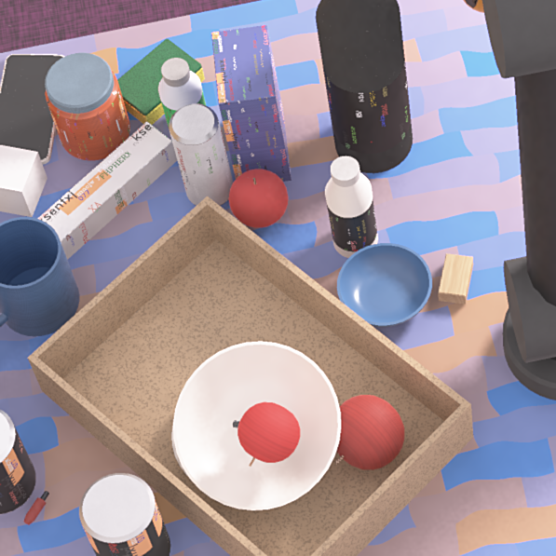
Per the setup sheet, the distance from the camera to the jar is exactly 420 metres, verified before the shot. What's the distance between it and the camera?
I think there's been a mix-up: it looks like 2.36 metres, not 420 metres.

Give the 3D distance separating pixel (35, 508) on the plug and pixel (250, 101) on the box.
0.48 metres

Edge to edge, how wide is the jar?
0.08 metres

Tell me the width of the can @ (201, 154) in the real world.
0.05 metres

